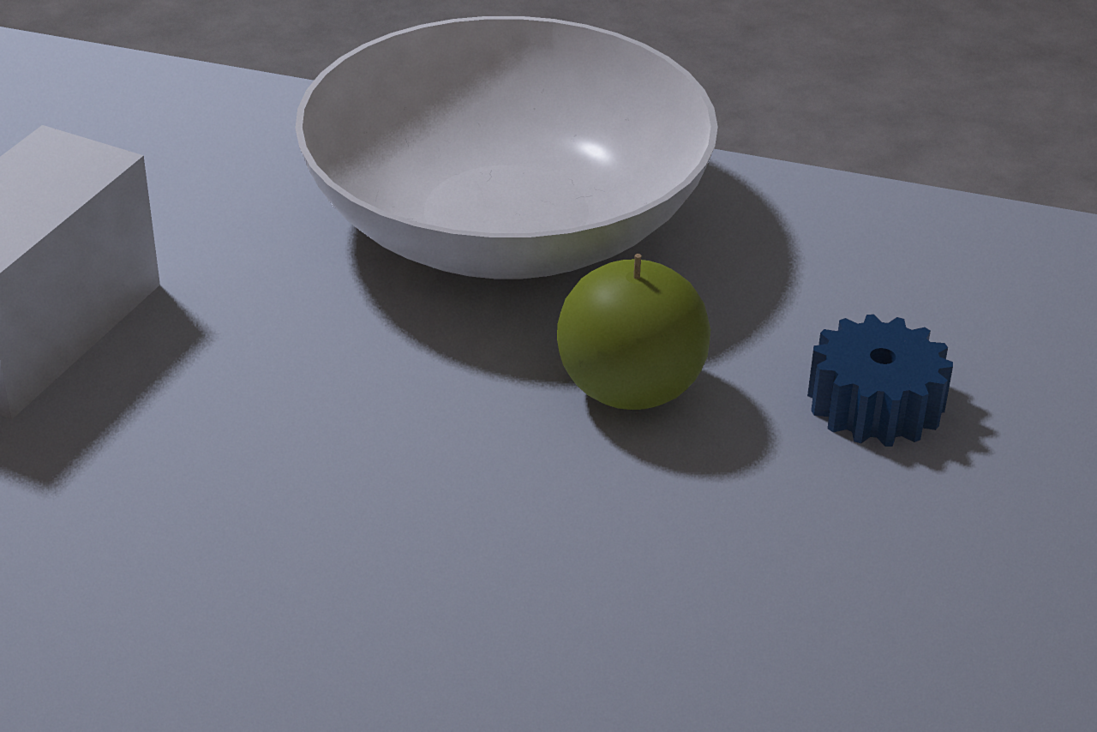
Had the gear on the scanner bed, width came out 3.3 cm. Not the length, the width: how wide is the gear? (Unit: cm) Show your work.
Actual size ≈ 3.3 cm (given)
No estimate is needed, so the answer is 3.3 cm.
